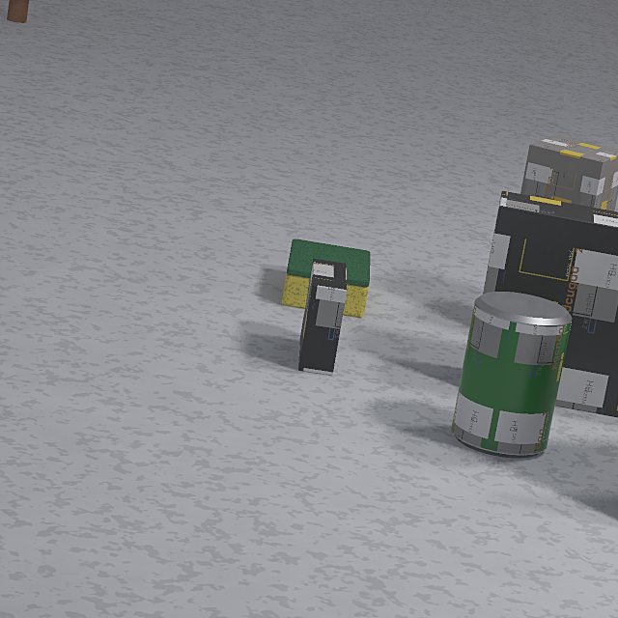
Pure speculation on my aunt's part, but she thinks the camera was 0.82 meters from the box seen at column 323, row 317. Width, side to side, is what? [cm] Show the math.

Distance: about 171.0 cm
Edges: (304, 314), (341, 320)
Span in the image = sqrt((341 - 304)^2 + (320 - 314)^2) = 37 px
Focal length: about 2150 px
Physical span = distance * span in the image / focal length = 171.0 * 37 / 2150 = 2.9 cm
